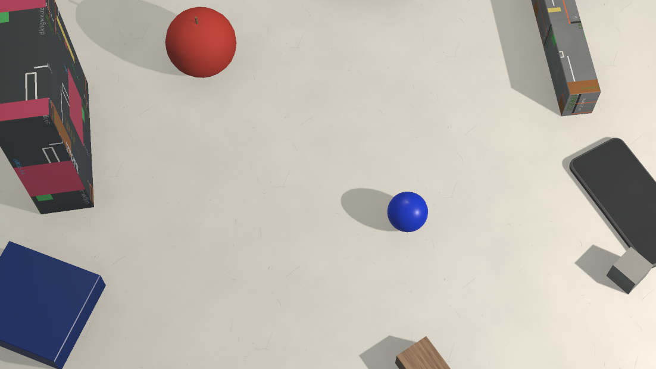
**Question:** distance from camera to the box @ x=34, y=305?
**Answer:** roughly 1.016 meters

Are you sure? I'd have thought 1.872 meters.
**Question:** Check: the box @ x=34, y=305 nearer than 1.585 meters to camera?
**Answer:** yes

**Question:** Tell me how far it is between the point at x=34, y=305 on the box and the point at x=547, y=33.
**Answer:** roughly 0.635 meters

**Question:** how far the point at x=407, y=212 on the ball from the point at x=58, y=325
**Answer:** roughly 0.368 meters

